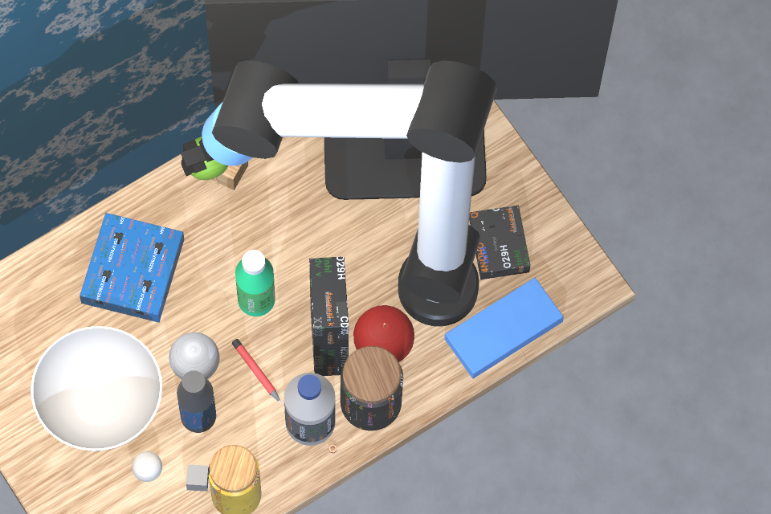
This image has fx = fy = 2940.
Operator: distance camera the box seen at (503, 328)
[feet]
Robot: Approximately 12.8 ft.
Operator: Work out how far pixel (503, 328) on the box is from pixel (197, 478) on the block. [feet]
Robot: Close to 1.5 ft.
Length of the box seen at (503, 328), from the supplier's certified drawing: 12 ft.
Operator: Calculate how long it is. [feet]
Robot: I think there's been a mix-up: it looks like 0.5 ft, not 12 ft.
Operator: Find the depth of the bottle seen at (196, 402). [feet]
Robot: Somewhere near 12.4 ft.
